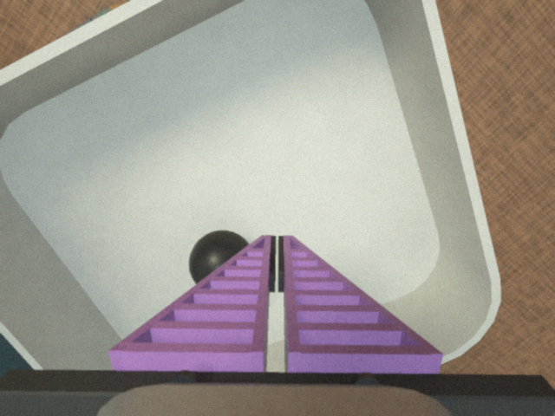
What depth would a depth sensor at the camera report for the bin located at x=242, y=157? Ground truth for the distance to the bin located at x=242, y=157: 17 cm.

17 cm.

